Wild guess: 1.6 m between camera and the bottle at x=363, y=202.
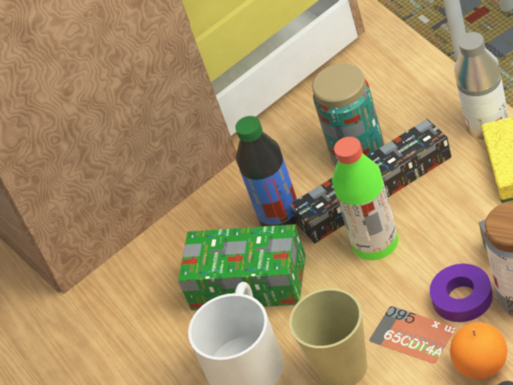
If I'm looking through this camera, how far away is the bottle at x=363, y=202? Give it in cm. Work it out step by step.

Physical size ≈ 5.5 cm
Endpoints: (339, 205), (385, 191)
Apparent size = sqrt((385 - 339)^2 + (205 - 191)^2) = 48 px
Focal length ≈ 1590 px
Distance from the camera = focal length * physical size / apparent size = 1590 * 5.5 / 48 = 182.2 cm
